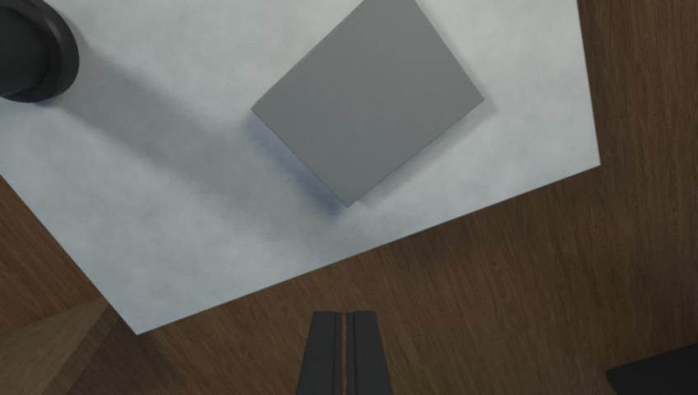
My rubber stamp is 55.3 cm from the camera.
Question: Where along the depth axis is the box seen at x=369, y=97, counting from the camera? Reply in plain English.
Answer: 34.4 cm or so.

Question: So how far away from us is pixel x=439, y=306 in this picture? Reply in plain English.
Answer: Roughly 154.1 cm from the viewpoint.

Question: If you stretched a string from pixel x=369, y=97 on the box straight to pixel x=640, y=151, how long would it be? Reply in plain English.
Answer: 133.4 cm or so.

